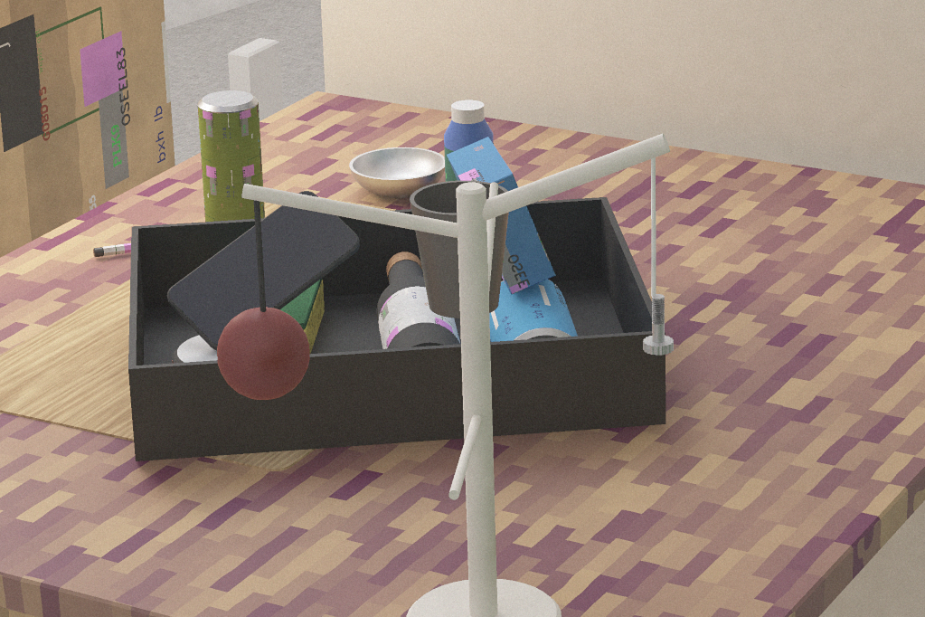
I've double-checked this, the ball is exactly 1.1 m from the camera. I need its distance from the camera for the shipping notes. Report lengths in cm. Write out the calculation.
Distance ≈ 110.0 cm (from the question)
Answer: 110.0 cm
